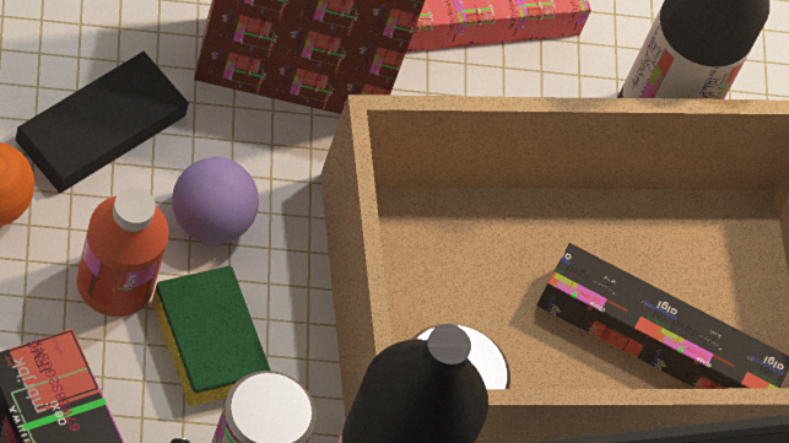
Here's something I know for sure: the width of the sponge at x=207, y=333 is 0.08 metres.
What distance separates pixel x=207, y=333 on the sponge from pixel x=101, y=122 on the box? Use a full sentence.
A straight line from pixel x=207, y=333 on the sponge to pixel x=101, y=122 on the box would be 0.24 metres long.
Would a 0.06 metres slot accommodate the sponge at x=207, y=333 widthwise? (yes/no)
No
